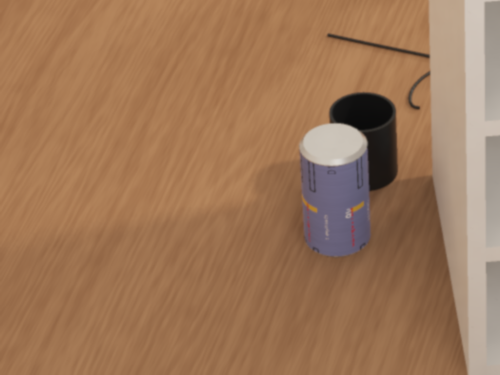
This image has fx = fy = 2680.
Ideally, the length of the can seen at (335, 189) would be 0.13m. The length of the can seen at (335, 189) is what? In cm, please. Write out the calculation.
Distance from the camera ≈ 262.3 cm
Edges: (332, 123), (337, 256)
Apparent span = √((337 - 332)² + (256 - 123)²) = 133 px
True span = distance from the camera × apparent span / focal length = 262.3 × 133 / 2680 = 13.0 cm
